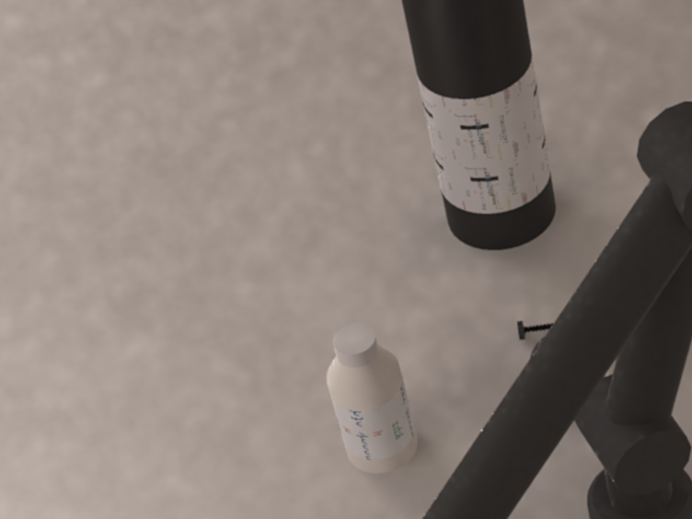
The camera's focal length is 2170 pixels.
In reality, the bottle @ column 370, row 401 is 0.05 m wide.
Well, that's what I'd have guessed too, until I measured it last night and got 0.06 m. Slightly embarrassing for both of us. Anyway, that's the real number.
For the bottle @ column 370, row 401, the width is 0.06 m.
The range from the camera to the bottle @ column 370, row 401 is 1.76 m.
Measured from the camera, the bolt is 1.9 m away.
